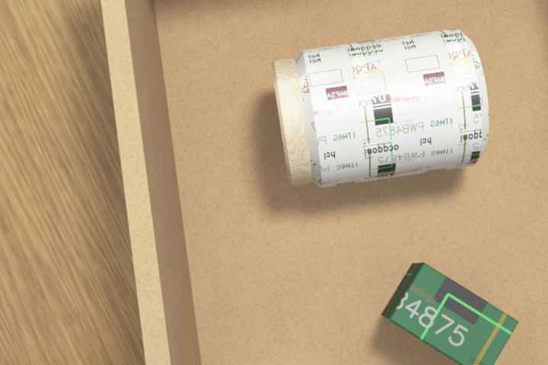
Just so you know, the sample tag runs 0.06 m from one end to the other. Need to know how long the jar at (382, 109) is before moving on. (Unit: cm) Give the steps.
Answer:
Distance from the camera ≈ 46.9 cm
Edge pixels: (280, 123), (487, 93)
Apparent size = √((487 − 280)² + (123 − 93)²) = 209 px
Focal length ≈ 810 px
Physical size = distance from the camera × apparent size / focal length = 46.9 × 209 / 810 = 12.1 cm
